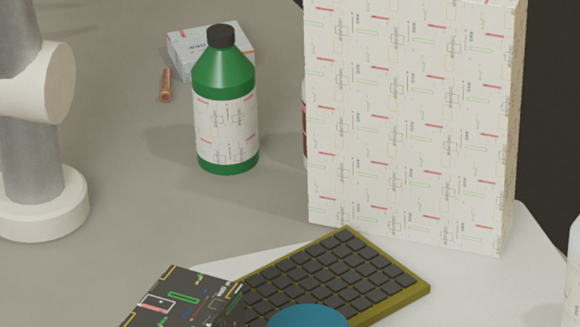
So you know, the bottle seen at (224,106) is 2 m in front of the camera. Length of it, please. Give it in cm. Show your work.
Distance ≈ 200.0 cm (given)
Endpoints: (220, 23), (228, 175)
Size in pixels = √((228 - 220)² + (175 - 23)²) = 152 px
Focal length ≈ 1670 px
True size = distance · size in pixels / focal length = 200.0 · 152 / 1670 = 18.2 cm
